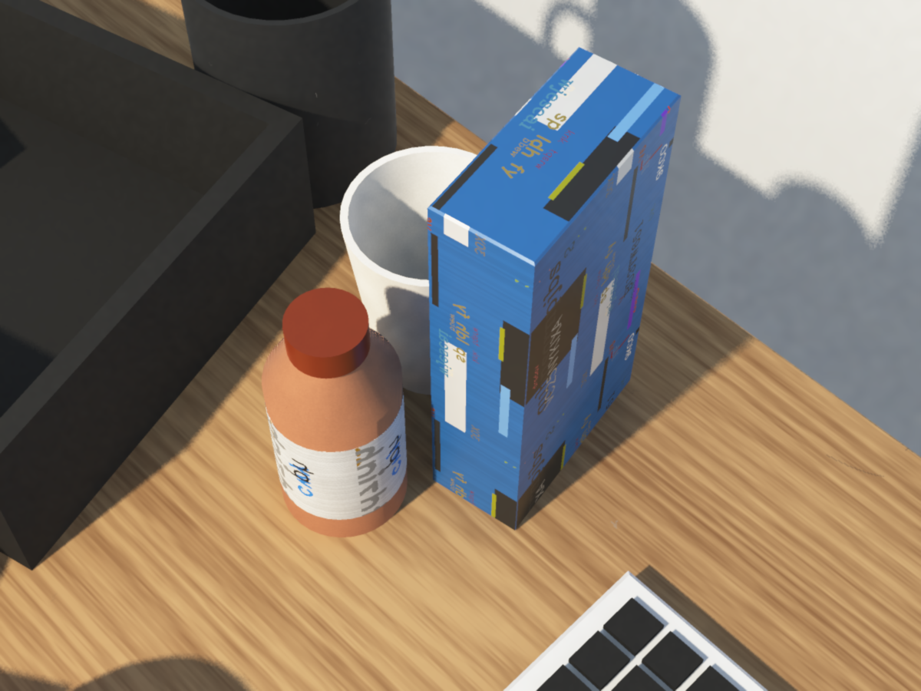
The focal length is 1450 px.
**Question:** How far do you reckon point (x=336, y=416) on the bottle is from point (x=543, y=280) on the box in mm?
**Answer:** I'd say 101 millimetres.

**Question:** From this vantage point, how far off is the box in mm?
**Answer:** The depth is 455 millimetres.

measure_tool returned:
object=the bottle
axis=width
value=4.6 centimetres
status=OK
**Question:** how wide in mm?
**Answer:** It's 46 millimetres.

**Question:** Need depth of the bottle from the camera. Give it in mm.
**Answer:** 474 millimetres from the camera.

